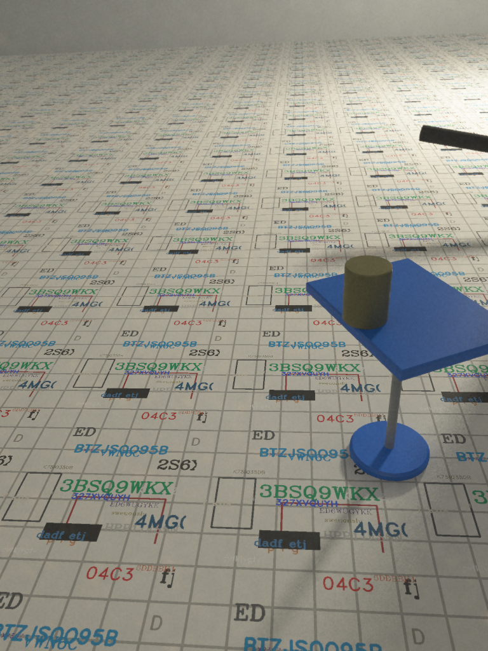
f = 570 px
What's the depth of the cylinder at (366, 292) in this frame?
approx. 33.3 centimeters
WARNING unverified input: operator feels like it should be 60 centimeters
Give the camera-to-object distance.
approx. 33.3 centimeters
